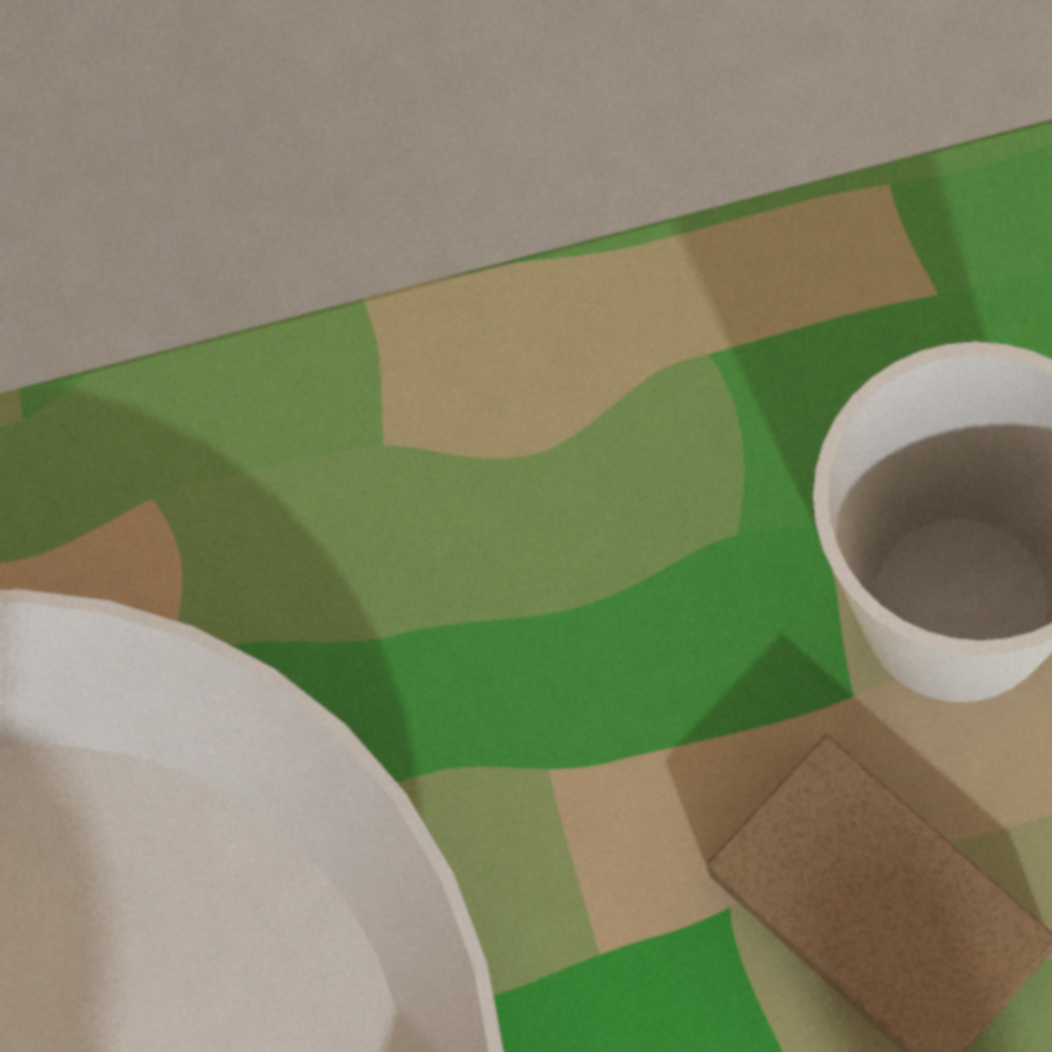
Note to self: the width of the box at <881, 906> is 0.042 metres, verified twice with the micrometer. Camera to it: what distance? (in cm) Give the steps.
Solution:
True size ≈ 4.2 cm (given)
Opposite edges: (819, 975), (942, 836)
Size in pixels = √((942 - 819)² + (975 - 836)²) = 186 px
Focal length ≈ 2350 px
Distance = focal length × true size / size in pixels = 2350 × 4.2 / 186 = 53.1 cm
